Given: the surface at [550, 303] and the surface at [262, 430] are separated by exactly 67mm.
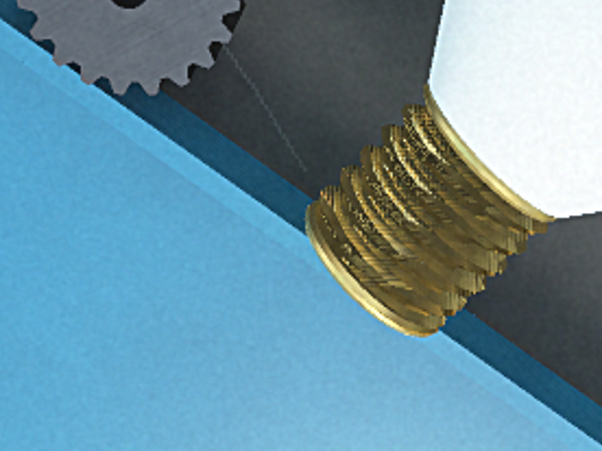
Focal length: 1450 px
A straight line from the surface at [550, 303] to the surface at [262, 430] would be 67mm long.
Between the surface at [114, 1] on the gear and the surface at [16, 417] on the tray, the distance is 100mm.
